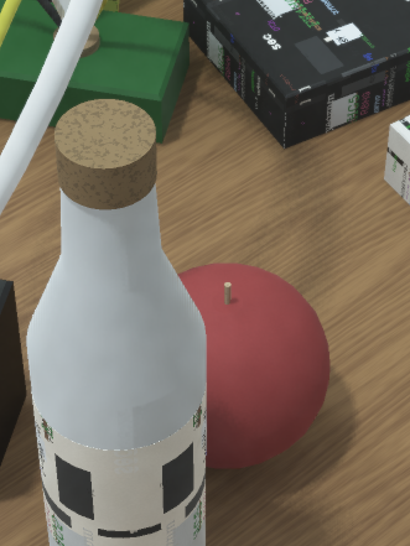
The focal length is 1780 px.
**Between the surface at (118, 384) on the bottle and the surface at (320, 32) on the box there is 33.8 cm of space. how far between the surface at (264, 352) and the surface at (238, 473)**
7.2 cm

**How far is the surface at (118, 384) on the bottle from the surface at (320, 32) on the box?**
33.8 cm

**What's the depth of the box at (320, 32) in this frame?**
86 cm

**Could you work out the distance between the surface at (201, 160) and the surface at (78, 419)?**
28.8 cm

